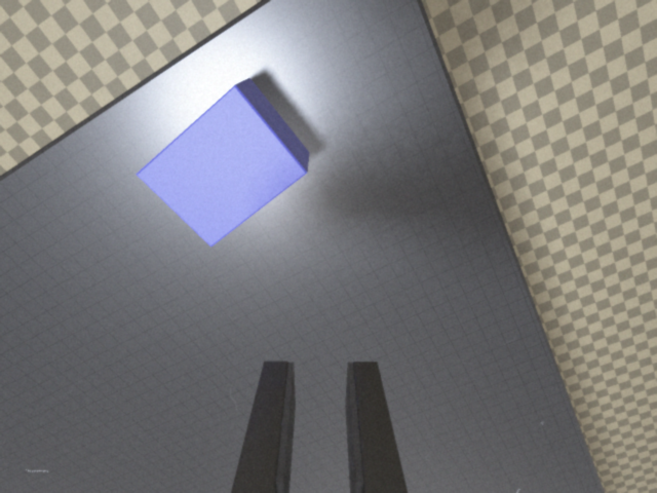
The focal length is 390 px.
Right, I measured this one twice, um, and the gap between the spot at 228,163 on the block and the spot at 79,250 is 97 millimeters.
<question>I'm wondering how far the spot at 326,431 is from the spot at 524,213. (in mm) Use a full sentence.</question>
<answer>Measured point to point, the spot at 524,213 and the spot at 326,431 are 783 millimetres apart.</answer>
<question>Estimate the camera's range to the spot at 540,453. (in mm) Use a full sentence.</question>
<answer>The distance from the camera to the spot at 540,453 is 252 millimetres.</answer>
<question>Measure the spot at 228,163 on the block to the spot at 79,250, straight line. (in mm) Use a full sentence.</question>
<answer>The Euclidean distance from the spot at 228,163 on the block to the spot at 79,250 measures 97 millimetres.</answer>
